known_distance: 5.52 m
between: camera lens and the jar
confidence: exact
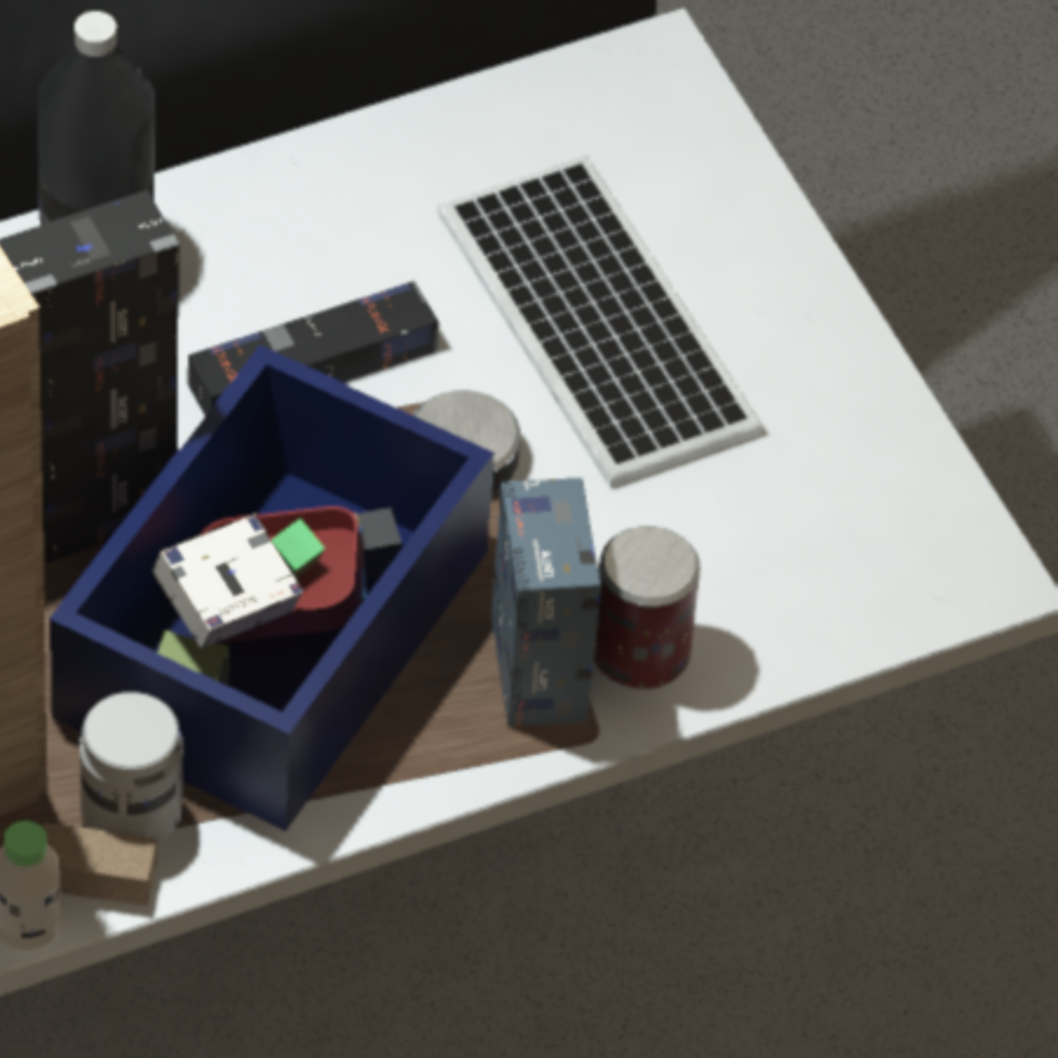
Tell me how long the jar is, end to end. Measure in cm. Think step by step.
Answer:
Depth ≈ 552.0 cm (given)
Edges: (131, 693), (131, 833)
Size in pixels = 833 − 693 = 140 px
Focal length ≈ 6180 px
Real size = depth × size in pixels ÷ focal length = 552.0 × 140 ÷ 6180 = 12.5 cm
